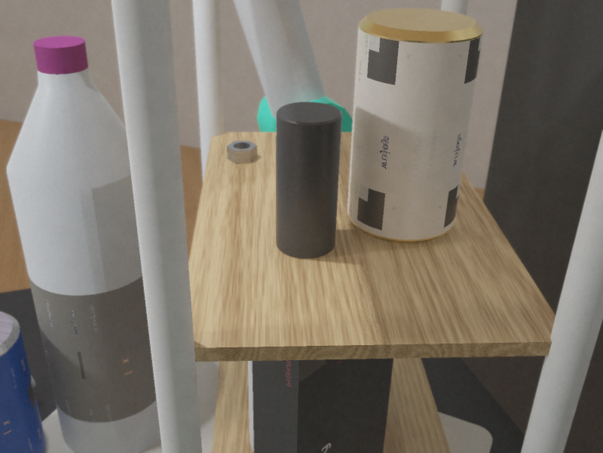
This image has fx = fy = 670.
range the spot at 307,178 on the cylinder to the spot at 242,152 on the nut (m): 0.144
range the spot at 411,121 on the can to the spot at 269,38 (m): 0.257
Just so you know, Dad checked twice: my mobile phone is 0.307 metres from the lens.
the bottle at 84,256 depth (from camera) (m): 0.428
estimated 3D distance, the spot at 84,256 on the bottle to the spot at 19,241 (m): 1.999
